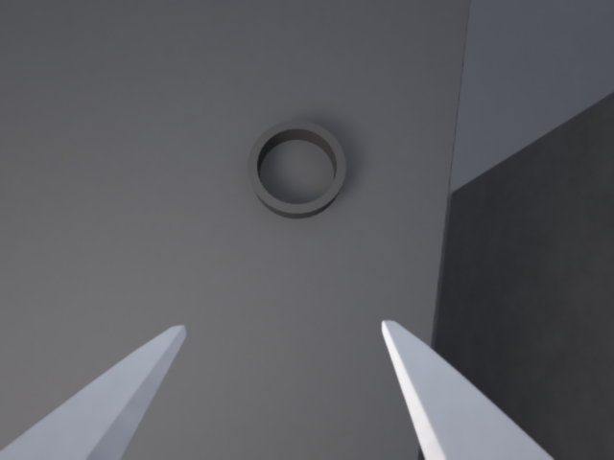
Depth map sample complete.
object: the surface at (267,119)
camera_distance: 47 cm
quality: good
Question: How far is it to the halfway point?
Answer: 23.5 cm

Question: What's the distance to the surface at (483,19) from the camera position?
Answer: 182.7 cm

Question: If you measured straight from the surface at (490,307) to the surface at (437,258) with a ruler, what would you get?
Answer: 86.5 cm

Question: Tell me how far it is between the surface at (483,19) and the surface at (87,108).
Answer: 216.6 cm

